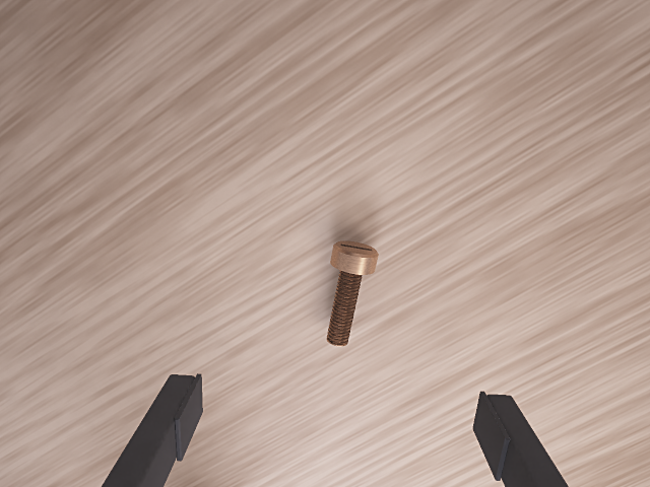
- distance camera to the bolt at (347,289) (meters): 0.28
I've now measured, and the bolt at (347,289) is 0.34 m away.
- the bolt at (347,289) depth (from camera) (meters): 0.34
